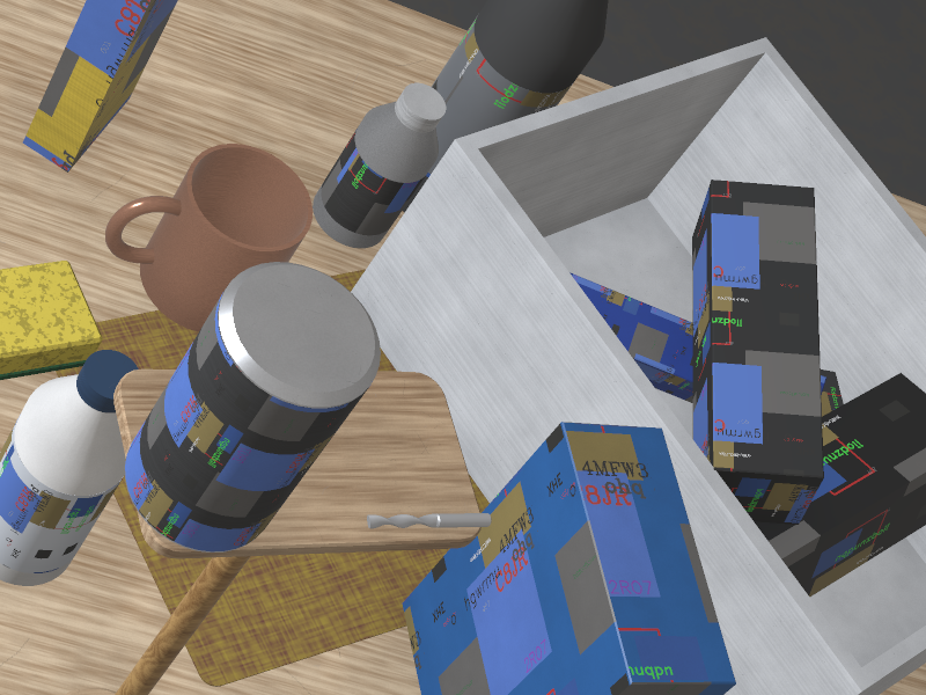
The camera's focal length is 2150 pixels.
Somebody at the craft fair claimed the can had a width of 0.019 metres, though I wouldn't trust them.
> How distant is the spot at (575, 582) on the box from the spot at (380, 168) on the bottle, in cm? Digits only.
37.1
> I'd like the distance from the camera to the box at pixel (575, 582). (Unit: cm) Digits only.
112
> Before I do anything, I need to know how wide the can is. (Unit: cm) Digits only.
6.4
